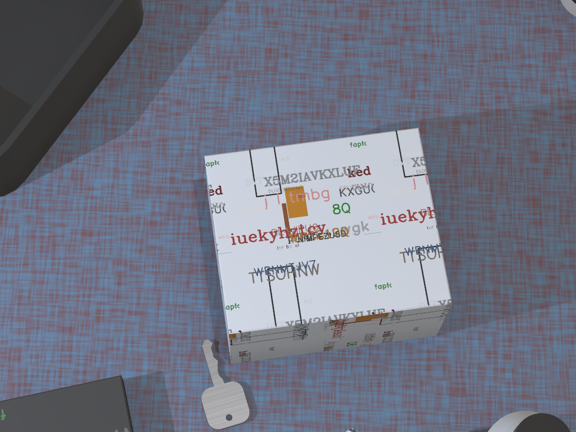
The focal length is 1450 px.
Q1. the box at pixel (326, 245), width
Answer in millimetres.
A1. Approximately 129 millimeters.

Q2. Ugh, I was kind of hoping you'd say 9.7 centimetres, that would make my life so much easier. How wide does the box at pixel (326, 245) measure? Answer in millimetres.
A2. Approximately 129 millimeters.

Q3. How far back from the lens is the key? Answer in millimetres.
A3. Approximately 882 millimeters.

